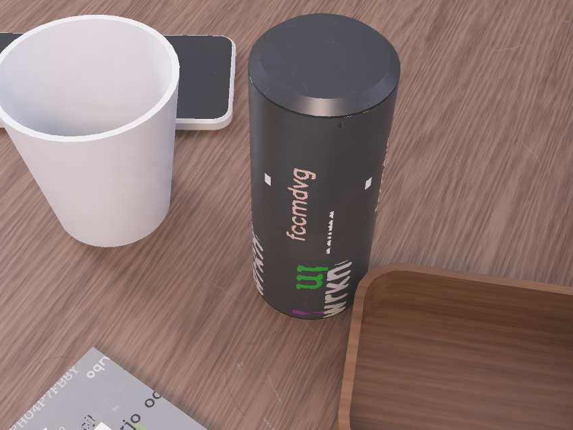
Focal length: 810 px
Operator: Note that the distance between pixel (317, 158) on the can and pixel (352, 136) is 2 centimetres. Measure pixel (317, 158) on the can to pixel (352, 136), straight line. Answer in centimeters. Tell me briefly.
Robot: 2 centimetres
